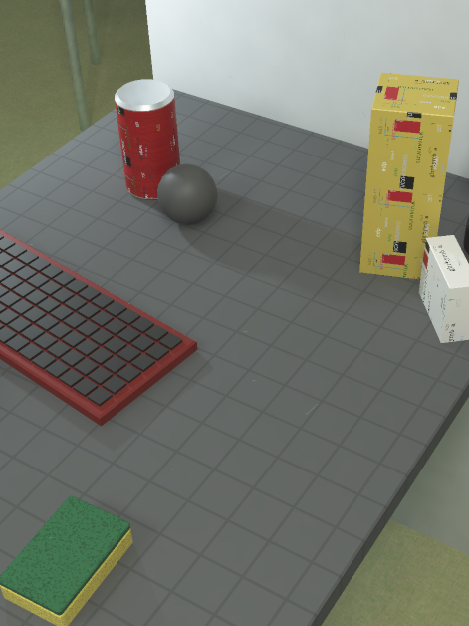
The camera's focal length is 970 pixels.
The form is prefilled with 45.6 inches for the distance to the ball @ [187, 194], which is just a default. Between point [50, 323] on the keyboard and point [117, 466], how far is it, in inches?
7.4 inches

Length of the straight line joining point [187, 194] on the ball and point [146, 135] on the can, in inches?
3.4 inches

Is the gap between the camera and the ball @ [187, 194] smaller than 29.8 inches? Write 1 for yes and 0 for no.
0

